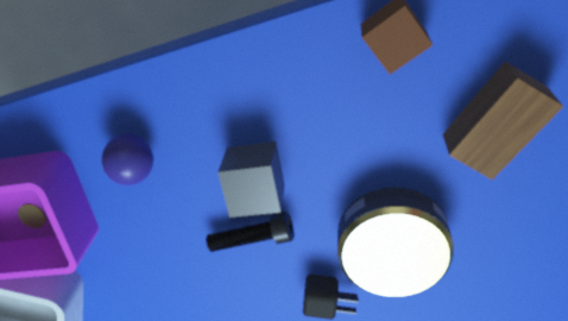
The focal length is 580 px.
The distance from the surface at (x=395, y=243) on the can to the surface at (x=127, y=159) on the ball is 207 millimetres.
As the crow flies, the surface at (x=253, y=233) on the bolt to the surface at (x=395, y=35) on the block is 190 millimetres.
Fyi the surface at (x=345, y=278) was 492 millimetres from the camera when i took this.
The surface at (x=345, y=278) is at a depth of 492 millimetres.
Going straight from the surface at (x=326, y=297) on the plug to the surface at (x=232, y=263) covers 86 millimetres.
